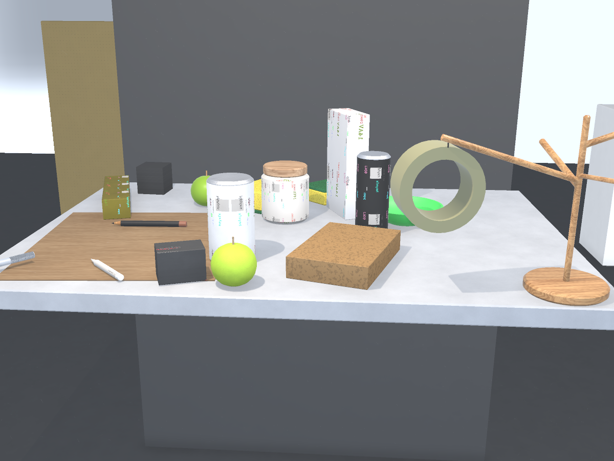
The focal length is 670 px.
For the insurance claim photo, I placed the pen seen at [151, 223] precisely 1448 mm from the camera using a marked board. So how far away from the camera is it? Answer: 1448 mm
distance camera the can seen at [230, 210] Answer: 1184 mm
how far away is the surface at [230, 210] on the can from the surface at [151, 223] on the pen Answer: 331 mm
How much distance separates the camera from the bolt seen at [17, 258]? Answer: 1202 mm
